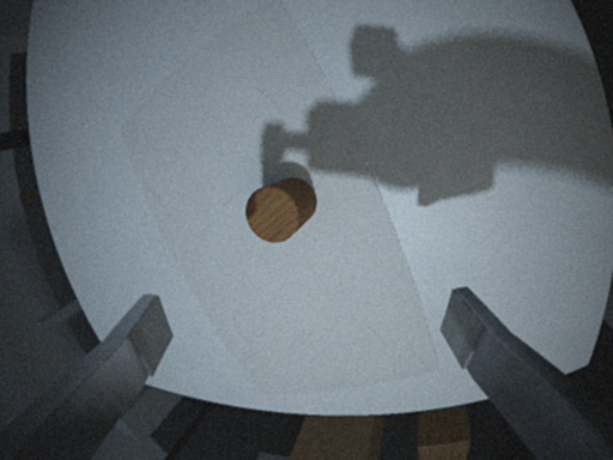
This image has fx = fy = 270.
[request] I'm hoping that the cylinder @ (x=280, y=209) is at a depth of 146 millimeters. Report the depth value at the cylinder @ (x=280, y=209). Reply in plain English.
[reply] Looks like 167 millimeters.
